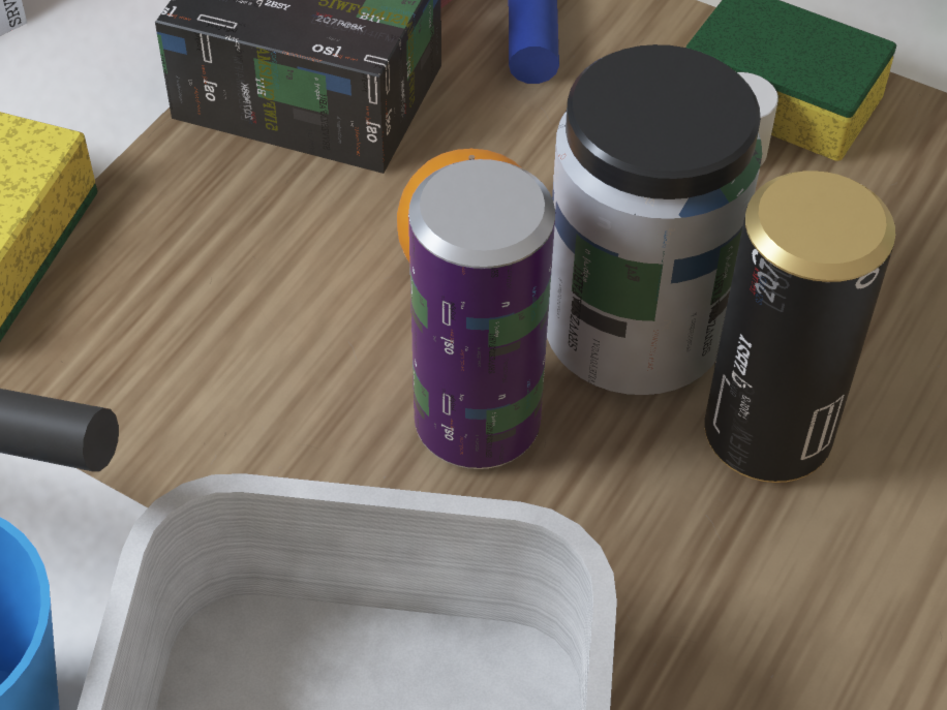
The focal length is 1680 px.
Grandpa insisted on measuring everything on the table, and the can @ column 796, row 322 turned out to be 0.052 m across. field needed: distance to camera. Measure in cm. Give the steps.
True size = 5.2 cm (your figure)
Edges: (725, 309), (863, 343)
Apparent size = √((863 − 725)² + (343 − 309)²) = 142 px
Distance from the camera = focal length × true size / apparent size = 1680 × 5.2 / 142 = 61.5 cm
